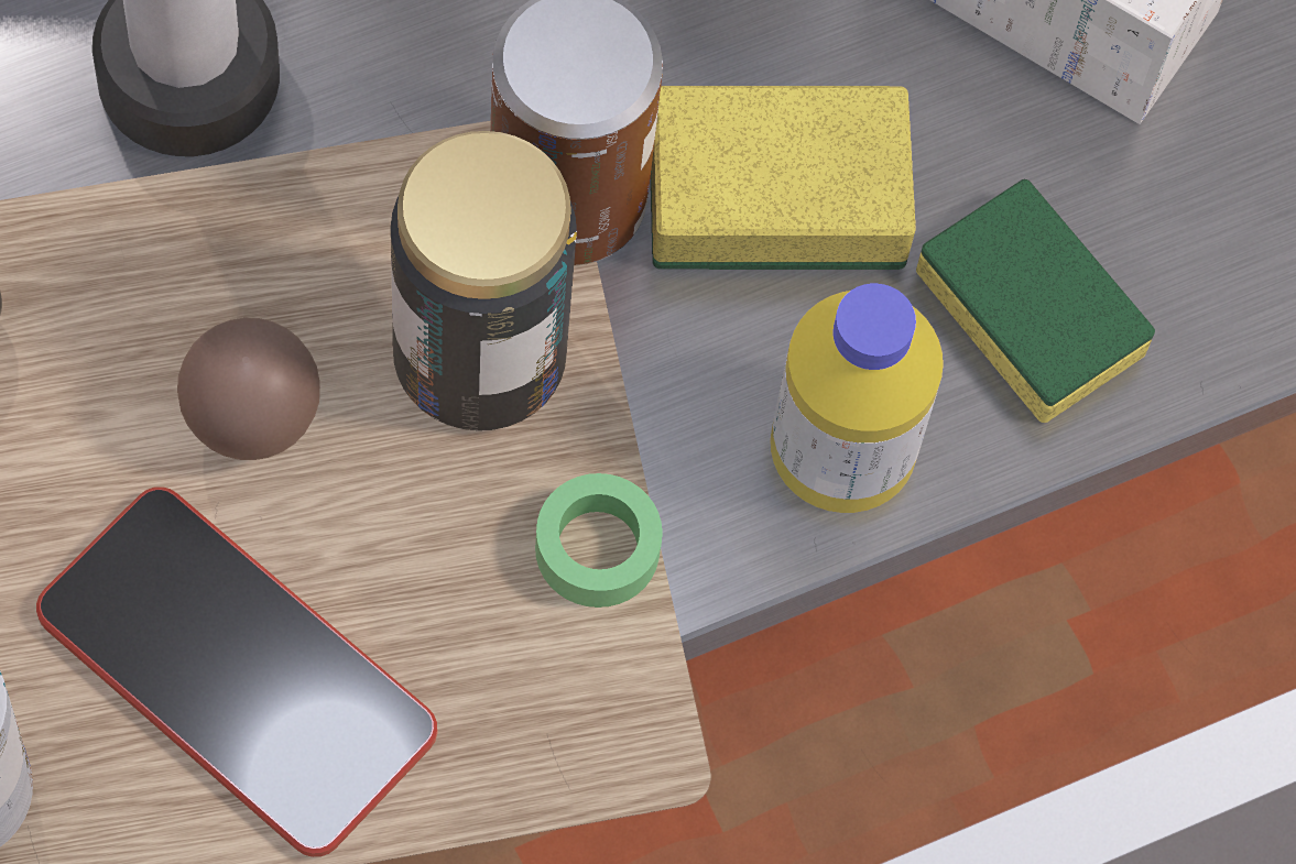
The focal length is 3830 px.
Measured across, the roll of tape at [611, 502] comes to 0.05m.
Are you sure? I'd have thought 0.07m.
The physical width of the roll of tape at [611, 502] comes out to 0.05m.
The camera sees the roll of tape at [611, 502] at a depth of 1.53m.
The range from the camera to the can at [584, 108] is 1.47m.
